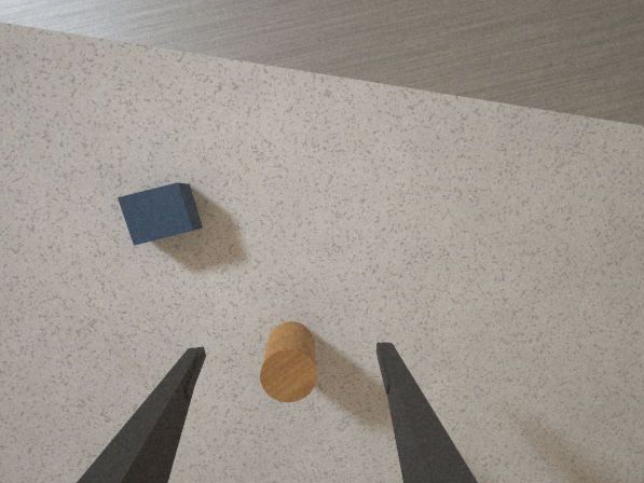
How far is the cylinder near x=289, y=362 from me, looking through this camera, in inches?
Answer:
6.1
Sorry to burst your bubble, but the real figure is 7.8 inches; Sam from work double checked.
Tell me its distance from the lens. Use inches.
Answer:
7.8
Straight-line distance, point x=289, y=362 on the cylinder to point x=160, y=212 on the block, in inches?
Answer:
4.9
